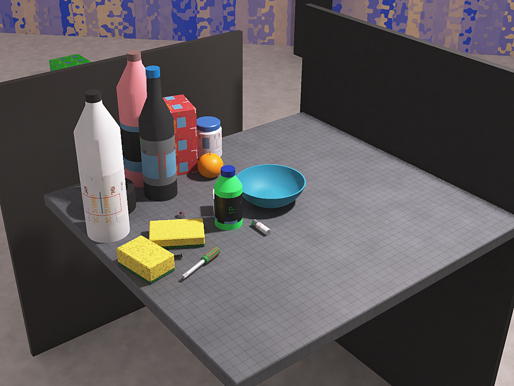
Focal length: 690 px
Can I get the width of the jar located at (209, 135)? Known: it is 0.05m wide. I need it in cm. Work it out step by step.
Actual size ≈ 5.0 cm (your figure)
No estimate is needed, so the answer is 5.0 cm.
